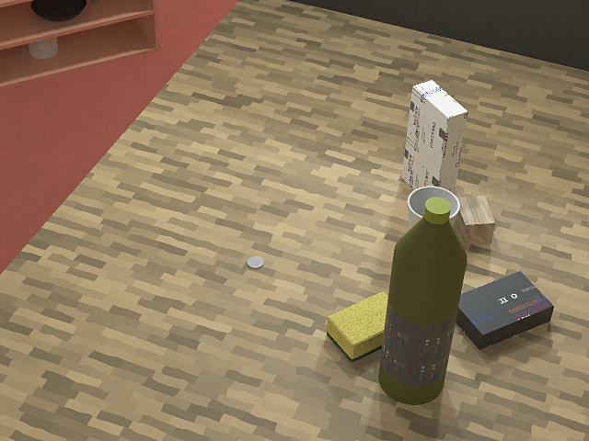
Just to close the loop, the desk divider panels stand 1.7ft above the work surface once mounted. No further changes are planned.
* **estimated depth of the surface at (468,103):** 6.4ft
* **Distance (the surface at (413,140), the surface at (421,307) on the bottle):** 1.5ft
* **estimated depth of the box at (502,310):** 5ft
